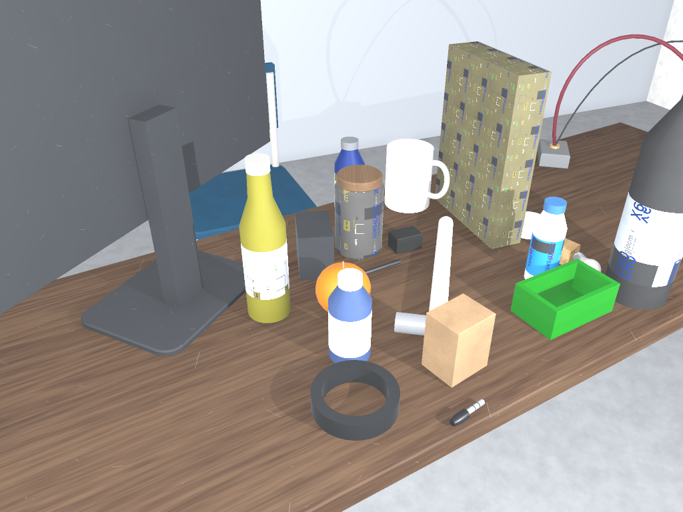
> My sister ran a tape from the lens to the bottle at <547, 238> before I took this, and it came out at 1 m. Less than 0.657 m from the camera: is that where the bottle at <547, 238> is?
no
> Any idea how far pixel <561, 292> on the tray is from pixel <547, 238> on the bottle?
0.102 m
